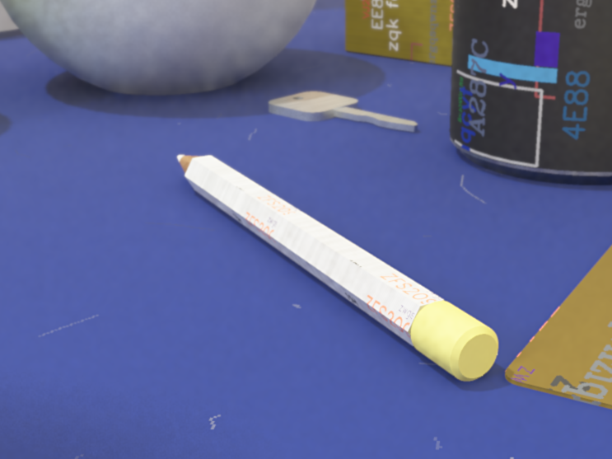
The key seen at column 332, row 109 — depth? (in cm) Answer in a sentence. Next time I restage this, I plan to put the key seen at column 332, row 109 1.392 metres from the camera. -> The scene depth at the key seen at column 332, row 109 is 33.8 cm.
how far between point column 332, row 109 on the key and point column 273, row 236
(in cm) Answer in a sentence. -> Taking depth into account, point column 332, row 109 on the key and point column 273, row 236 are 12.6 cm apart.
